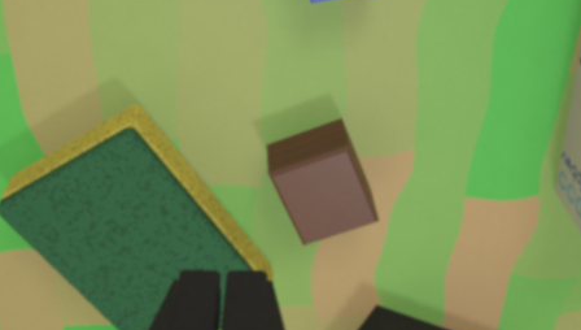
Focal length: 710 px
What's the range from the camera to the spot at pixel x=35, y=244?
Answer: About 29.1 cm
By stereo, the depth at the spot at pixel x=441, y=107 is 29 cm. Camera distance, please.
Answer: 29 cm
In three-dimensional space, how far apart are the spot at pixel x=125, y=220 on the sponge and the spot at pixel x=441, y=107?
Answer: About 13.6 cm
